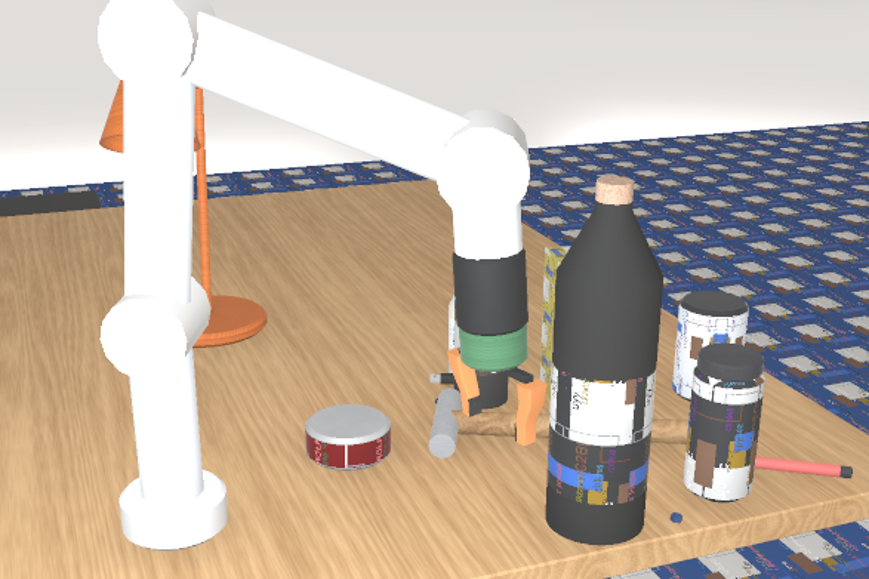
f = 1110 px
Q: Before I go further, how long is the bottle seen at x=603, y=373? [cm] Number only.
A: 31.7
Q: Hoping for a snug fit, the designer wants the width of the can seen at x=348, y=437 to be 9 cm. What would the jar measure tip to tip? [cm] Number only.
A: 14.6
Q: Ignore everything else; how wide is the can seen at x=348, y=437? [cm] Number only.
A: 8.2
